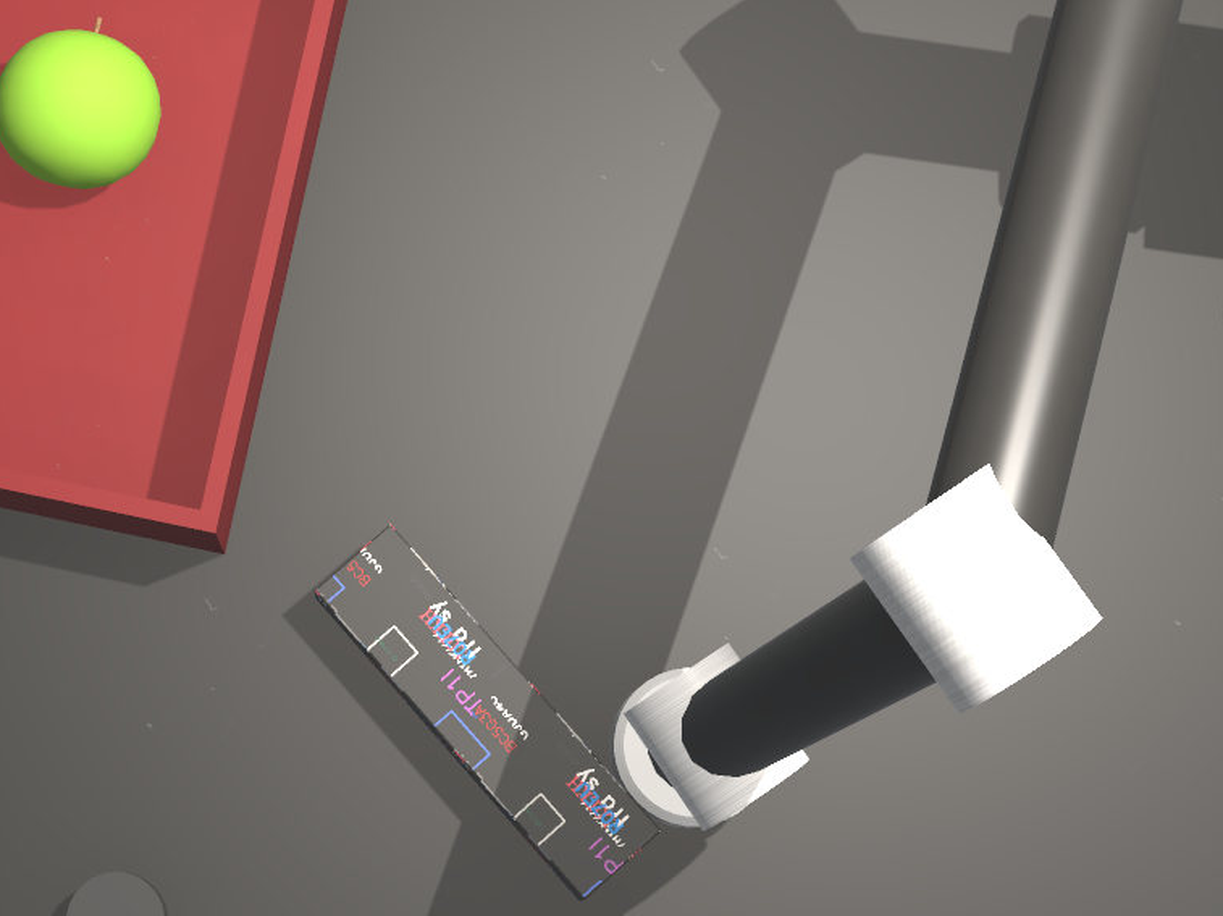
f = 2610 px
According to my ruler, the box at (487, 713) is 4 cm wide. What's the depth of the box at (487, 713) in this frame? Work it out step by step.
True size ≈ 4.0 cm (your figure)
Endpoints: (446, 747), (526, 678)
Apparent size = √((526 − 446)² + (747 − 678)²) = 106 px
Distance = focal length × true size / apparent size = 2610 × 4.0 / 106 = 98.5 cm
